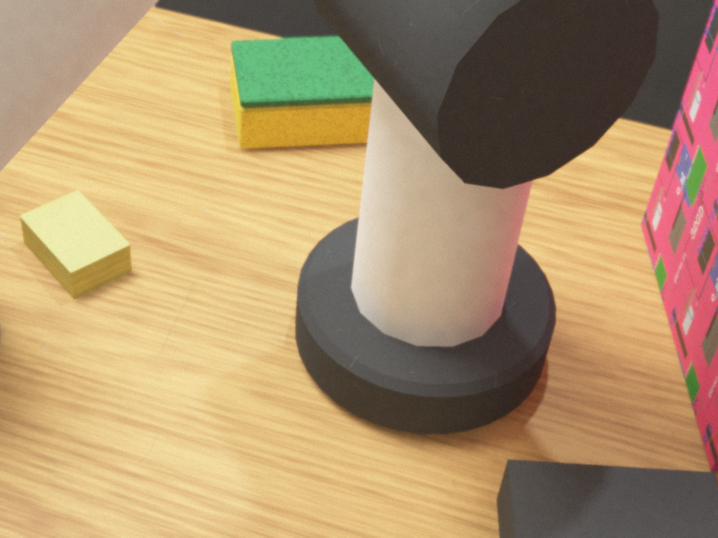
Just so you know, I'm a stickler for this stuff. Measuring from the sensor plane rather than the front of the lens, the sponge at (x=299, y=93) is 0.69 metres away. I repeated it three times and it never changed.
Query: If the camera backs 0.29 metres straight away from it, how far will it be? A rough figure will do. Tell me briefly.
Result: That would be 0.98 metres.
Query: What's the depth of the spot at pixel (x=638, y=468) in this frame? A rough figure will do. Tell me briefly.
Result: The camera is 0.53 metres from the spot at pixel (x=638, y=468).
